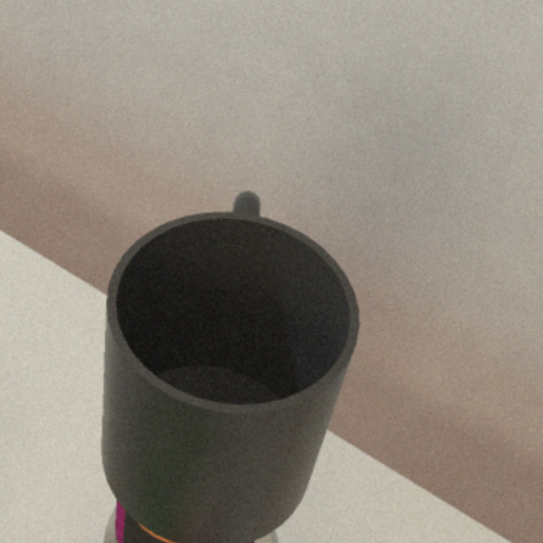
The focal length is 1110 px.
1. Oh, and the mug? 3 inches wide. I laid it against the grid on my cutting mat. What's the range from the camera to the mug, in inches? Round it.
17 inches.
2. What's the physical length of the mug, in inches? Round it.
5 inches.
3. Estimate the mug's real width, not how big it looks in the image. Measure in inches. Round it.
3 inches.
